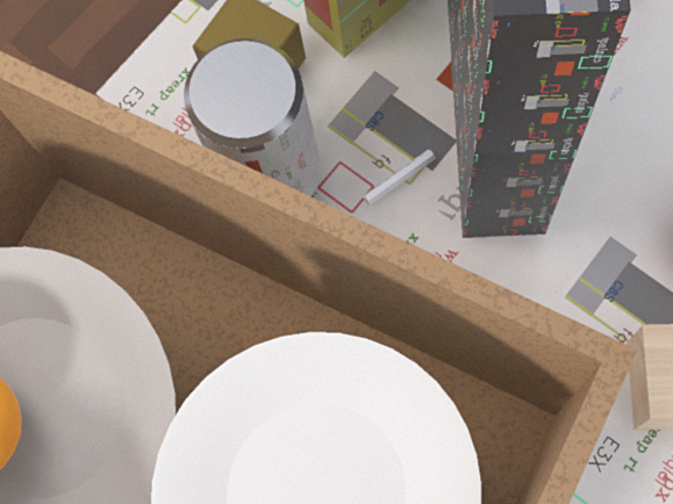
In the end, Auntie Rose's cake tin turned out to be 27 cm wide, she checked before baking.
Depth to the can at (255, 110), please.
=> The depth is 58.4 cm.
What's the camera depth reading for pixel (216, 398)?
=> Depth: 50.2 cm.
